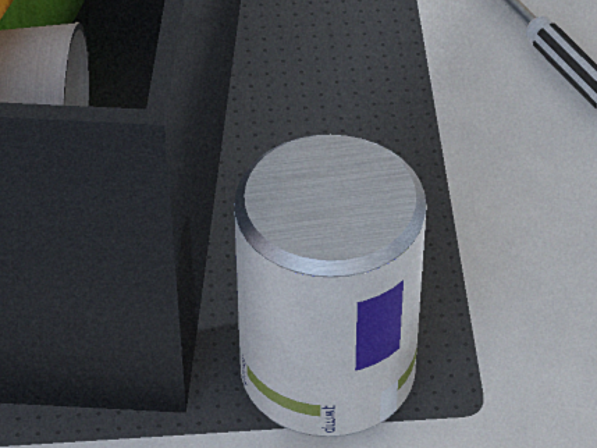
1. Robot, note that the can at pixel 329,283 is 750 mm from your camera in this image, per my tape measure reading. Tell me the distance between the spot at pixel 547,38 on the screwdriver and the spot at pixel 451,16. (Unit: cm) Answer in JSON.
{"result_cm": 5.7}
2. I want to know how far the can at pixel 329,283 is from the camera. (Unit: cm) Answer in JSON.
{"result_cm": 75}
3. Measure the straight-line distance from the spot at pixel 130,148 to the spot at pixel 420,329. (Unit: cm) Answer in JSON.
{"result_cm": 20}
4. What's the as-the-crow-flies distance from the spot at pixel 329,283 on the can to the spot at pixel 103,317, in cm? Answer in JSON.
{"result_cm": 10}
